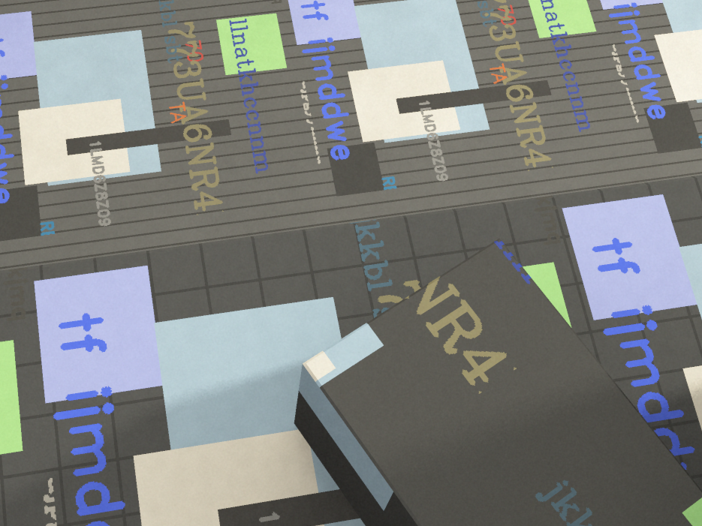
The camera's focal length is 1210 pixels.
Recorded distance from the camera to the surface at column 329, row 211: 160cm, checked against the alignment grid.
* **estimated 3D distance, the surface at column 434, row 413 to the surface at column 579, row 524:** 7.1cm
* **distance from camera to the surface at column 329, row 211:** 160cm
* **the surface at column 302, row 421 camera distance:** 55.1cm
